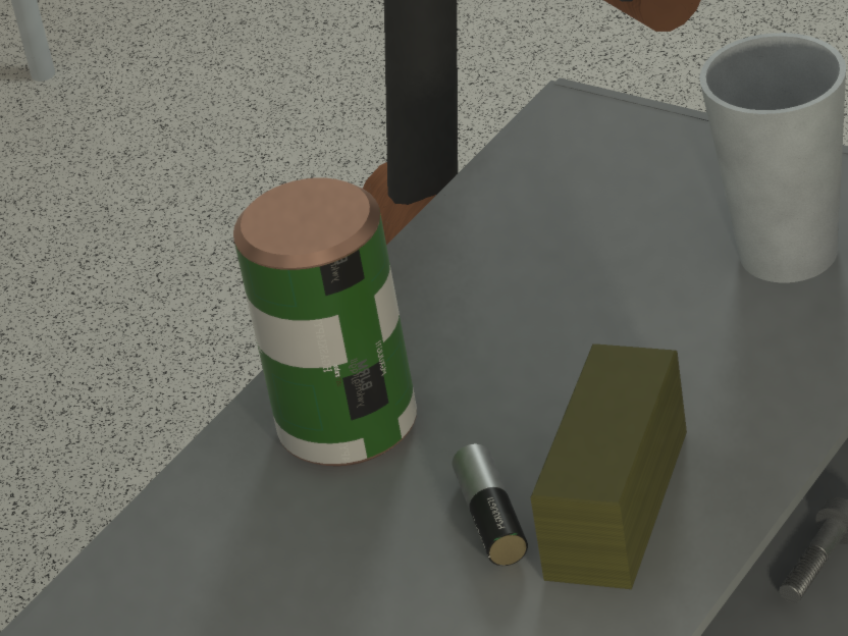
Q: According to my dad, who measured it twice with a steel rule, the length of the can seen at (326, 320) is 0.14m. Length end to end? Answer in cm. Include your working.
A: Actual size = 14.0 cm (your figure)
So the length is 14.0 cm.
